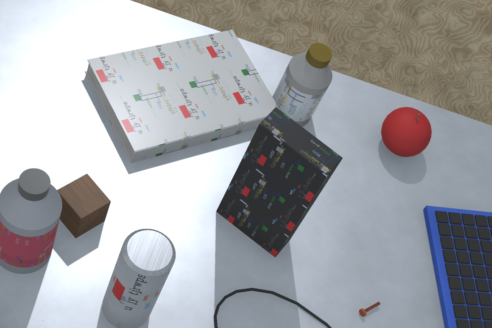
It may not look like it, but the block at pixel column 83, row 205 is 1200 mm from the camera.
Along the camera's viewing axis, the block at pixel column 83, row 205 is 1200 mm out.
